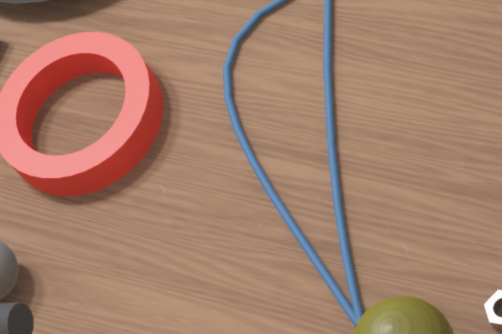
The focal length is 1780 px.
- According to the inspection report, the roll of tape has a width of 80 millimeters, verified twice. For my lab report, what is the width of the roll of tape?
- 80 millimeters.
